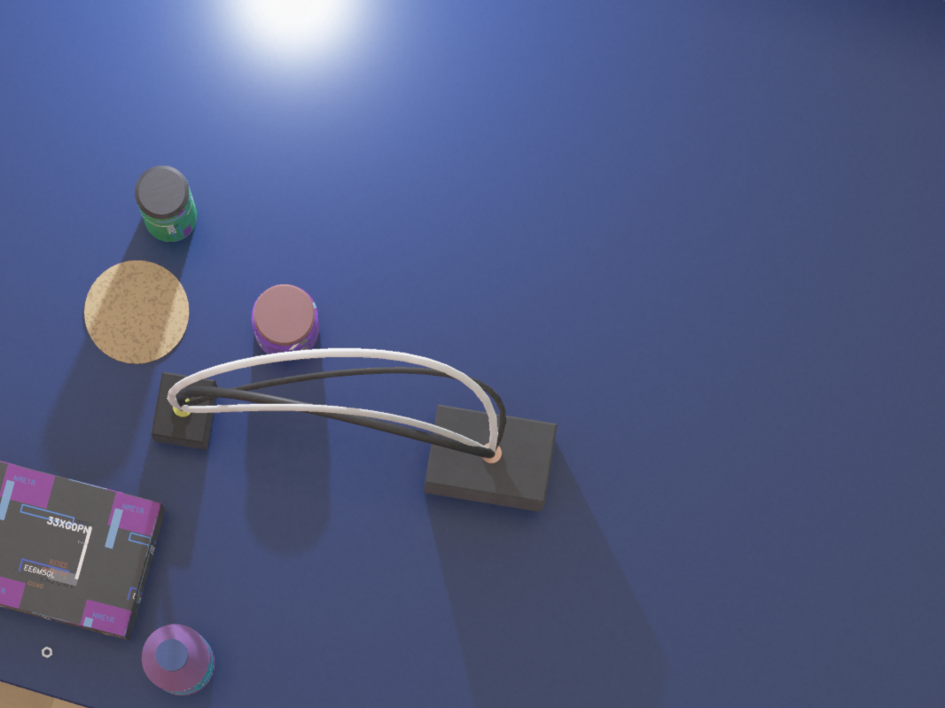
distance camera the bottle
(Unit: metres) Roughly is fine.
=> 3 metres
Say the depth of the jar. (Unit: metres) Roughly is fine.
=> 3.2 metres
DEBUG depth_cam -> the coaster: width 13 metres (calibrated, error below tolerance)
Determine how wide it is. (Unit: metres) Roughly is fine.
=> It looks closer to 0.1 metres, so I'd double-check that 13 metres.
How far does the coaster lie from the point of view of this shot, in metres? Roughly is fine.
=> 3.2 metres
